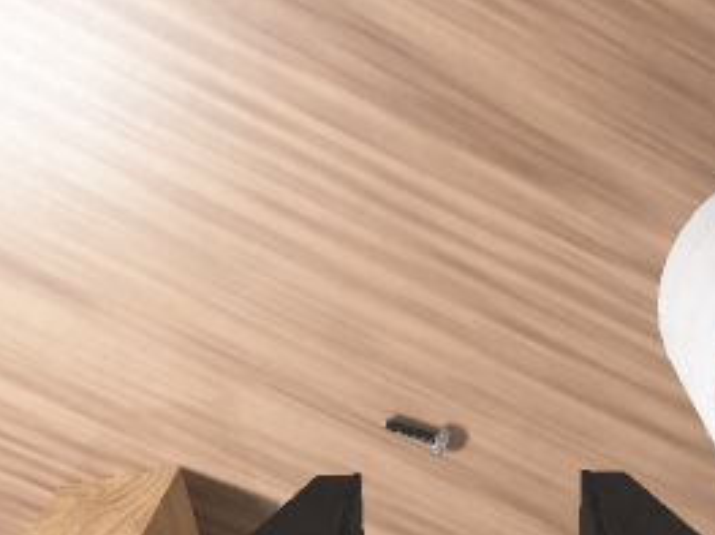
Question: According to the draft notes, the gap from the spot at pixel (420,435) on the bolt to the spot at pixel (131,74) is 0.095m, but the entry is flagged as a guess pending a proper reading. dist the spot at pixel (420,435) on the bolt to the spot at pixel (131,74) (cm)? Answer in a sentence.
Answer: The Euclidean distance from the spot at pixel (420,435) on the bolt to the spot at pixel (131,74) measures 13.9 centimeters.

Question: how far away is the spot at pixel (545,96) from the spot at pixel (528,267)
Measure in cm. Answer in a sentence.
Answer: The segment joining the spot at pixel (528,267) and the spot at pixel (545,96) has a length of 5.3 centimeters.

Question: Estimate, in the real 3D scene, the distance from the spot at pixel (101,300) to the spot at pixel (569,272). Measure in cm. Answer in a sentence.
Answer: As the crow flies, the spot at pixel (101,300) to the spot at pixel (569,272) is 14.4 centimeters.

